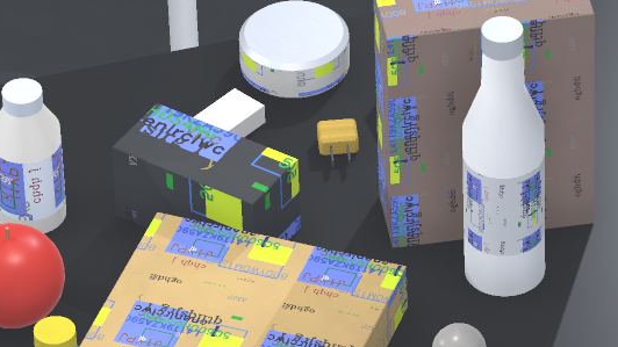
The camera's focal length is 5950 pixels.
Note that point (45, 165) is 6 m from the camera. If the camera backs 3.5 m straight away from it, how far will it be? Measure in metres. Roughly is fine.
That would be 9.5 m.
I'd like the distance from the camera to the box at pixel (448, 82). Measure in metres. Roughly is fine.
The depth is 5.9 m.
